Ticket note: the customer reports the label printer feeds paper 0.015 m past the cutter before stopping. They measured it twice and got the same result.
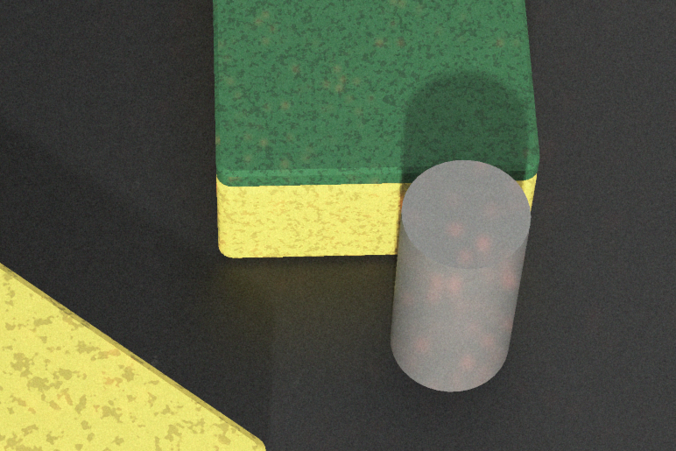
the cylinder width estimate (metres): 0.026
